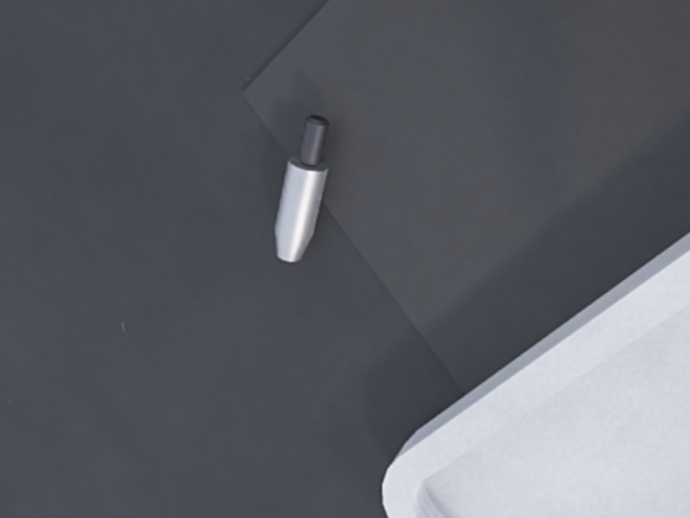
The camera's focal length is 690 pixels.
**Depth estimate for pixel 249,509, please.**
0.214 m.

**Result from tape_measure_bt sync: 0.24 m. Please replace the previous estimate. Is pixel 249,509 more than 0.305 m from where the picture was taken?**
No.

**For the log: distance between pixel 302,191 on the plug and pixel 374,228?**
0.021 m.

